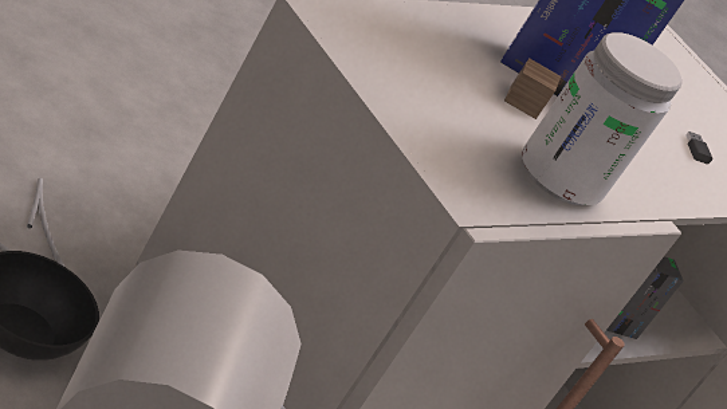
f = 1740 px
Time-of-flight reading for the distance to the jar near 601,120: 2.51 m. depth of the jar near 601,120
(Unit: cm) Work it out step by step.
Distance from the camera ≈ 251.0 cm (your figure)
Answer: 251.0 cm
